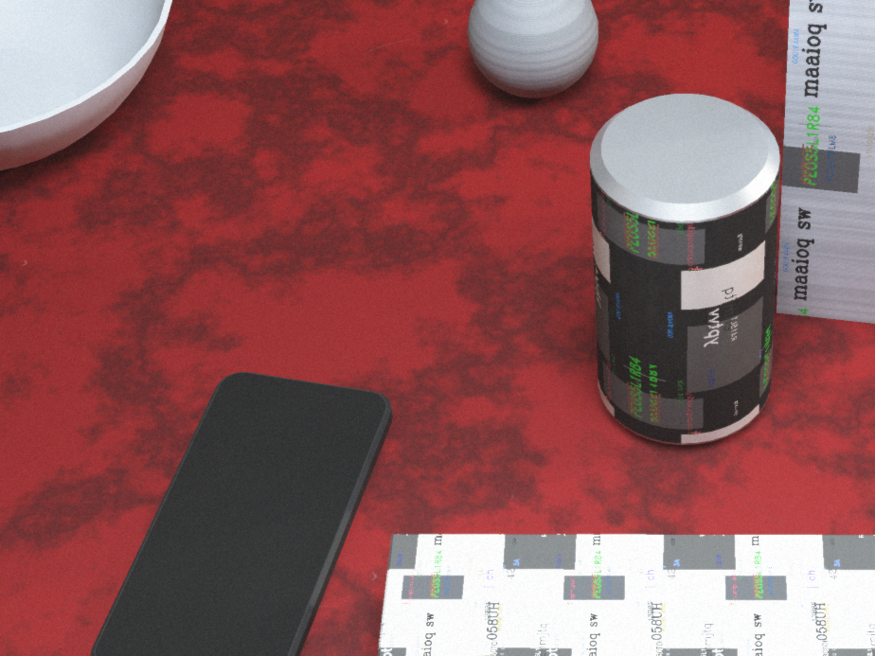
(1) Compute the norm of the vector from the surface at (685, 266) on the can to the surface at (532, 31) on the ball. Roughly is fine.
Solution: About 21 cm
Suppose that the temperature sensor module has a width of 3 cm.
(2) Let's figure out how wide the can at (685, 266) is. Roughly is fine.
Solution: About 6 cm
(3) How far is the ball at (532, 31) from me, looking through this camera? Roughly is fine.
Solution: About 95 cm
